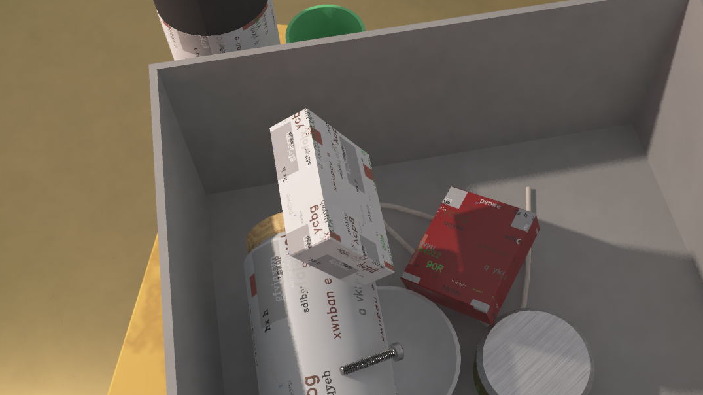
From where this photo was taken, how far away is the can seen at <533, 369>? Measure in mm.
~558 mm

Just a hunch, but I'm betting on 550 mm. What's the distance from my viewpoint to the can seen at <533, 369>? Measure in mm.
~558 mm

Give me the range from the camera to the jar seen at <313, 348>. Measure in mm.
~487 mm

